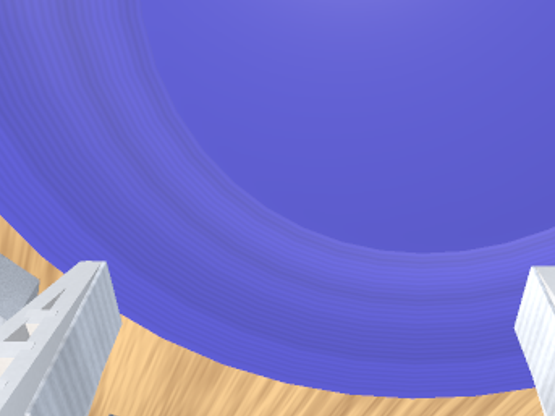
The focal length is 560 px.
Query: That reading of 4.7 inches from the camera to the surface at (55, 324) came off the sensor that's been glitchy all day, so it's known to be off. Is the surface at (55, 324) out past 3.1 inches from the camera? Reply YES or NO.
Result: YES.
